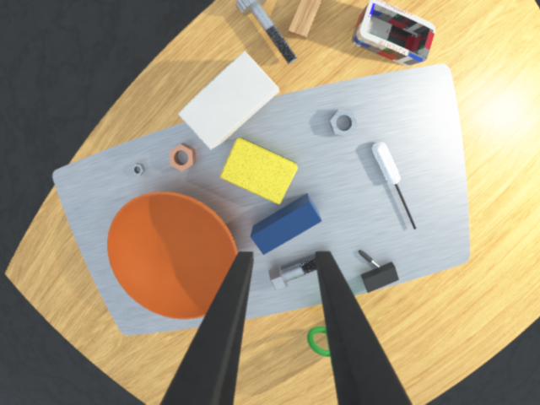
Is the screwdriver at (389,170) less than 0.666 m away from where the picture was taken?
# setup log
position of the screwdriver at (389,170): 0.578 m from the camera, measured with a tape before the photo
yep
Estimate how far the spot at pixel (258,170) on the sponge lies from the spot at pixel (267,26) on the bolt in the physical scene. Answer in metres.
0.254 m
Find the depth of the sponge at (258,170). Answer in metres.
0.576 m
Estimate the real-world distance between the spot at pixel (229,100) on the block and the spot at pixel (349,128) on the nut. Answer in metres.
0.222 m
